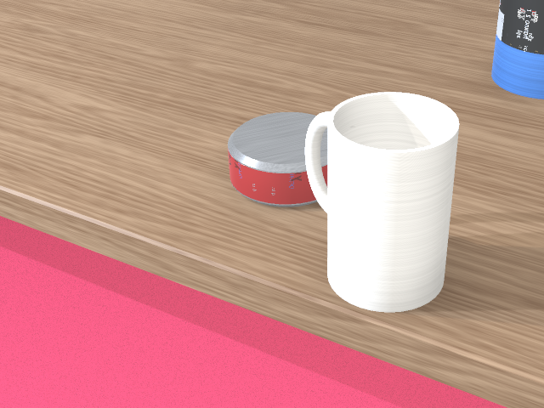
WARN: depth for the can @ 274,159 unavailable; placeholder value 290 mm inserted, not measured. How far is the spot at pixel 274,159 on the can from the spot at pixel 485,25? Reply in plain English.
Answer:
About 383 mm apart.
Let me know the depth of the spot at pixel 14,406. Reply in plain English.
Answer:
Estimated at 1584 mm.
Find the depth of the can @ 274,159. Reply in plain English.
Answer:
580 mm, roughly.
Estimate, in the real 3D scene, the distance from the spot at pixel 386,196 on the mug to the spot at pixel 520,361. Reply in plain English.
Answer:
Roughly 116 mm.
